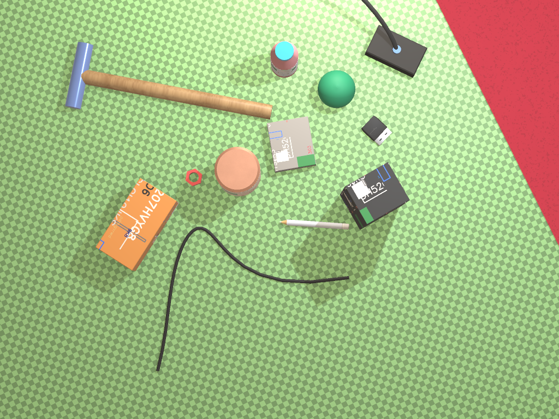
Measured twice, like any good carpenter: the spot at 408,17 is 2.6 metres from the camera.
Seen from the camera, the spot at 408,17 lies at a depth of 2.6 metres.
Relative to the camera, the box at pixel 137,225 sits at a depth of 2.5 metres.
